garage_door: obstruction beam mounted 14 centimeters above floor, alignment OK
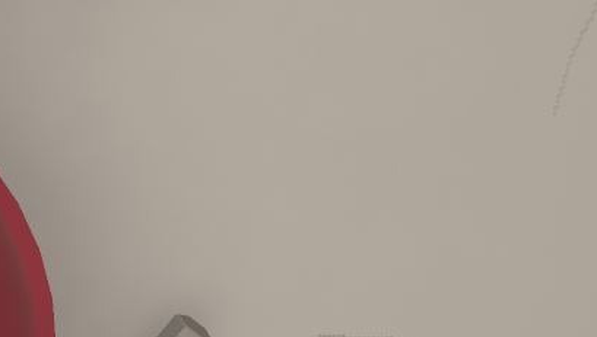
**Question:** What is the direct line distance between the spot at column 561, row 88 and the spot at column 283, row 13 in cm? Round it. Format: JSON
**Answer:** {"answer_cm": 5}

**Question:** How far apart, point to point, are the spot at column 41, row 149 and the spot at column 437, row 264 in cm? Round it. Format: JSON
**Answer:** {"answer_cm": 7}

